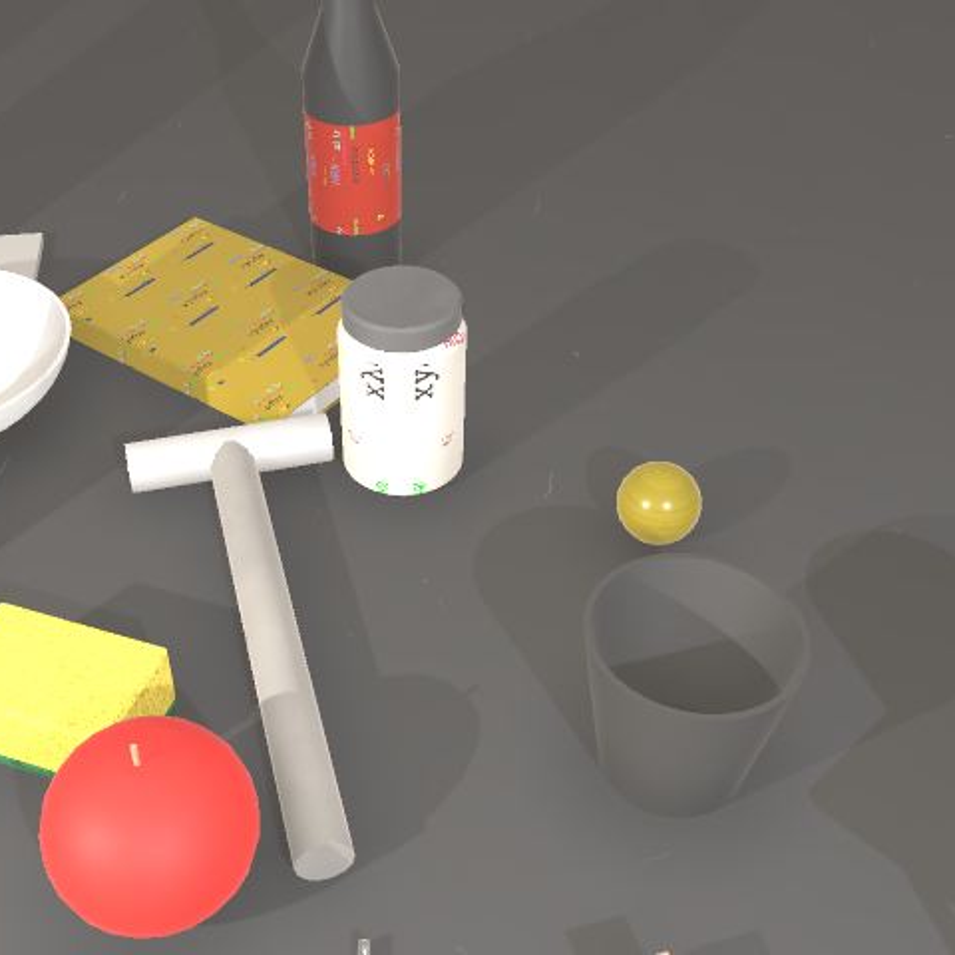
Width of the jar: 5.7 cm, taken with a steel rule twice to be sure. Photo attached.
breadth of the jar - 5.7 cm.
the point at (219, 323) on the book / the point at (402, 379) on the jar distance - 17.6 cm.
